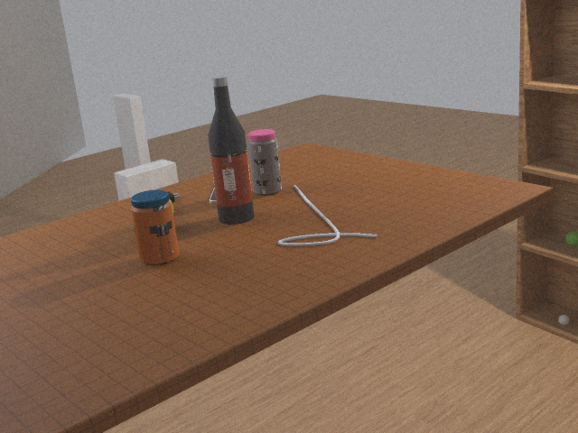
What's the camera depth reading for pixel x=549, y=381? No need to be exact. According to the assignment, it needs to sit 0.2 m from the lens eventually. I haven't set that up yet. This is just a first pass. 2.5 m
